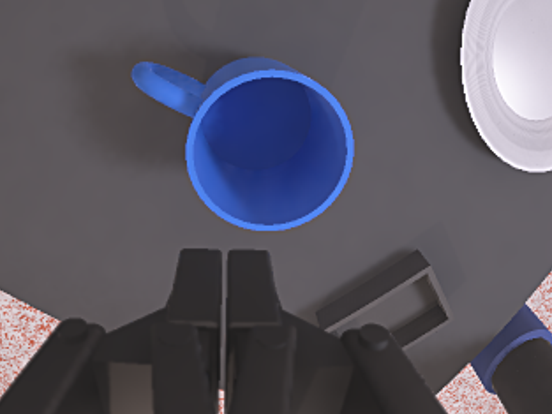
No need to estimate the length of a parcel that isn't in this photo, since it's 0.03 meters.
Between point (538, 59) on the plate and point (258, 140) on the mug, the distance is 0.214 meters.
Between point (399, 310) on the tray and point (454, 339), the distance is 0.081 meters.
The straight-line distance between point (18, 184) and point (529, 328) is 0.457 meters.
